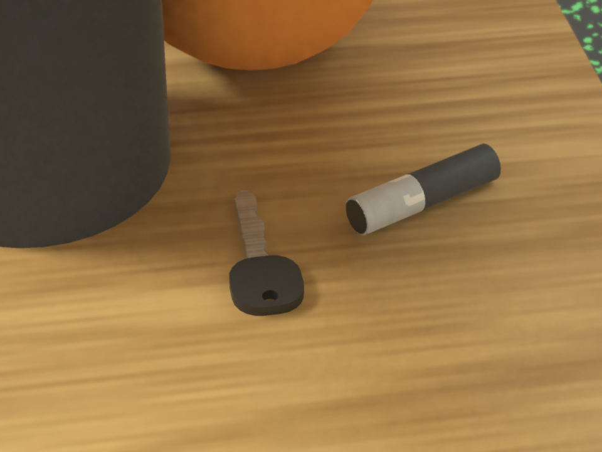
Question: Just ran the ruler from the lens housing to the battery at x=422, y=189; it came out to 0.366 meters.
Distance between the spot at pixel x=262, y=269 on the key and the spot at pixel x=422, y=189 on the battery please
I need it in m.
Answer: 0.049

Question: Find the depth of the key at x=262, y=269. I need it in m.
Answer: 0.351

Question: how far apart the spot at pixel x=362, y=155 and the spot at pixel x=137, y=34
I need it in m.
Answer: 0.081

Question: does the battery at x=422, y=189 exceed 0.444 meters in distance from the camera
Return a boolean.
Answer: false

